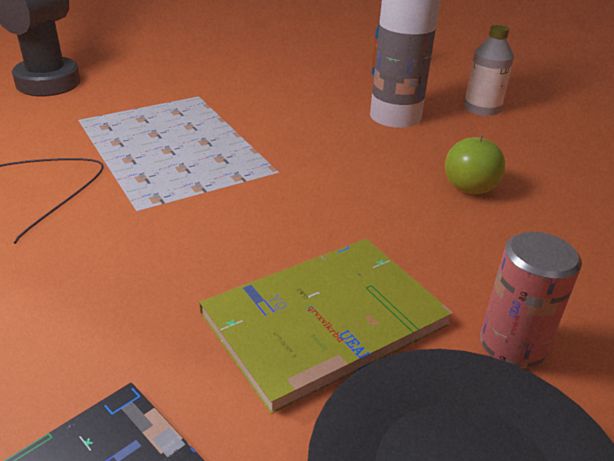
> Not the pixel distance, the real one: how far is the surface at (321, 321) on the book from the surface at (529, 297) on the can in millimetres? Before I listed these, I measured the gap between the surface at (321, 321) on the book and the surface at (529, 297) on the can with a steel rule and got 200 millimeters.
That's given as 200 mm.
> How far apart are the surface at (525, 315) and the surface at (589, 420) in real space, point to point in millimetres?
101 mm
